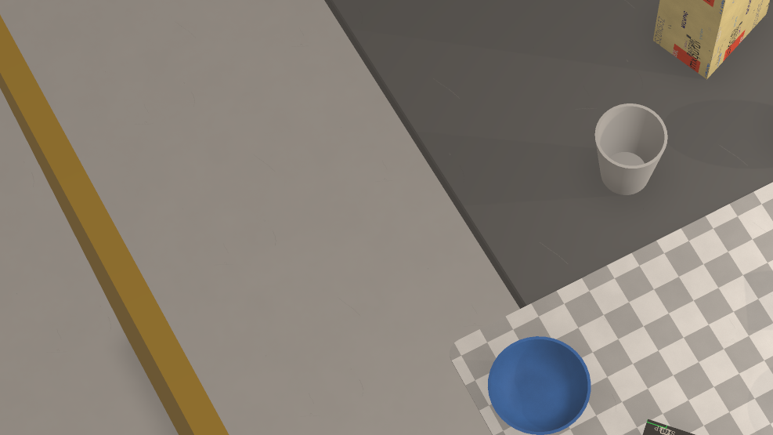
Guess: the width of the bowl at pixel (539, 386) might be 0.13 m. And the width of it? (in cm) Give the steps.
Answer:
Depth ≈ 174.3 cm
Endpoints: (488, 385), (590, 385)
Size in the image = 590 - 488 = 102 px
Focal length ≈ 1820 px
Real size = depth * size in the image / focal length = 174.3 * 102 / 1820 = 9.8 cm
